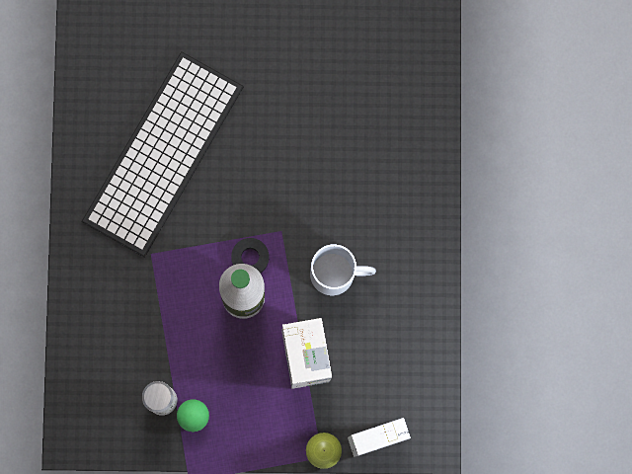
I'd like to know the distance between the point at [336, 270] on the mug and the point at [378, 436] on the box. 35 cm
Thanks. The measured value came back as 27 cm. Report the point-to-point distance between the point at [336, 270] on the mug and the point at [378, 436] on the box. 27 cm
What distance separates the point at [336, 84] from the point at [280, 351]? 39 cm
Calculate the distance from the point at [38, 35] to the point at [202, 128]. 74 cm
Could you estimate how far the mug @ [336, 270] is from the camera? 248 cm
